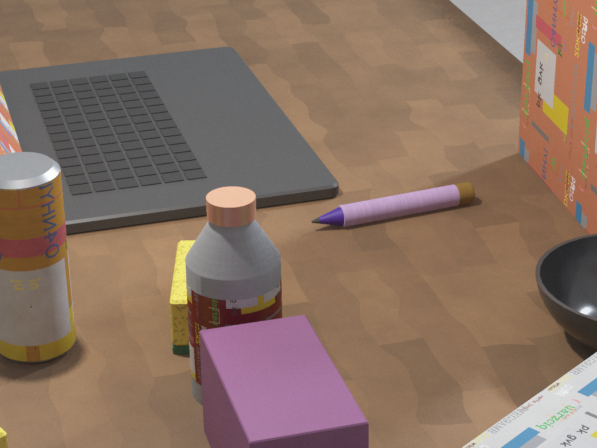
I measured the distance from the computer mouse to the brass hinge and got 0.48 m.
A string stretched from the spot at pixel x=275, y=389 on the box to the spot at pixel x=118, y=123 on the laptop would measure 0.56 m.
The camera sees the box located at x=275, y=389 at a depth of 0.82 m.
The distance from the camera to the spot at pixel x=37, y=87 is 1.41 m.
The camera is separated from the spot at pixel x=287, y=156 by 1.26 m.
